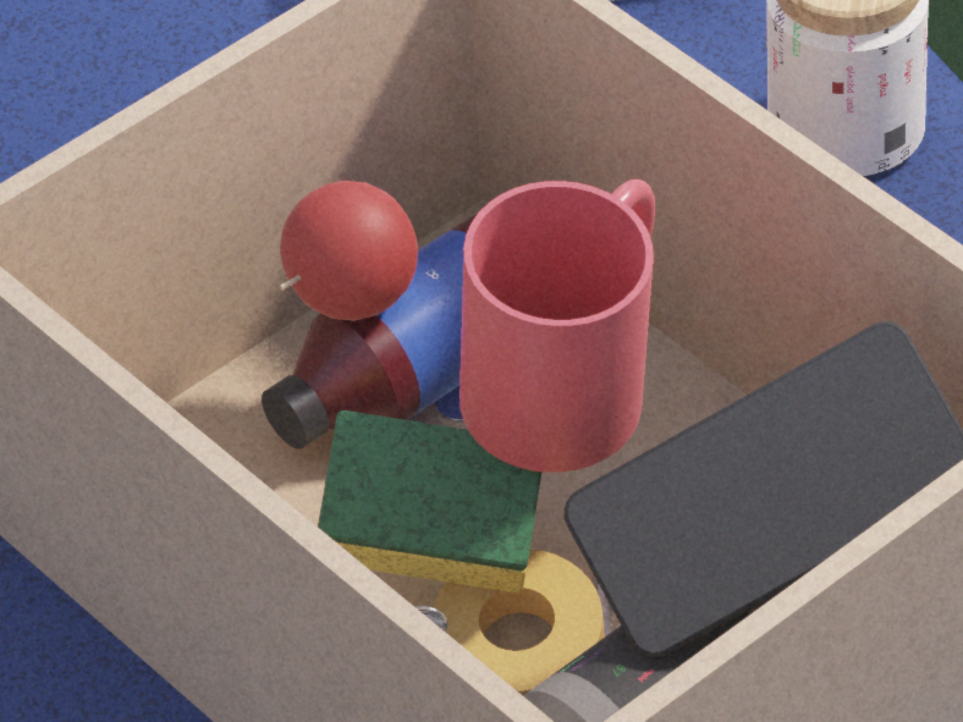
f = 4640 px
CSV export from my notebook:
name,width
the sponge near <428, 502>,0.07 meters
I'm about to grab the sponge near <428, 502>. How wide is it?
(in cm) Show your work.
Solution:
Real span ≈ 7.0 cm (given)
There's nothing to calculate: the width is 7.0 cm.
